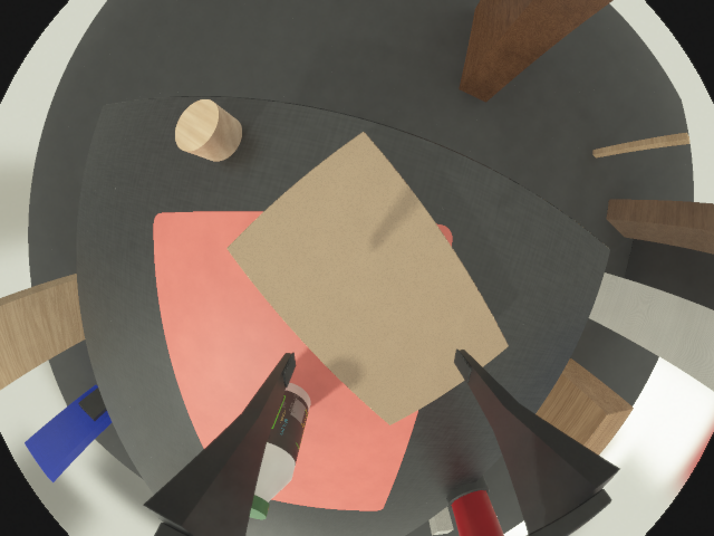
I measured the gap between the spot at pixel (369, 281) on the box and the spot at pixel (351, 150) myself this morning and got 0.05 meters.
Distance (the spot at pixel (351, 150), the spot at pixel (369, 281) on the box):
0.05 meters
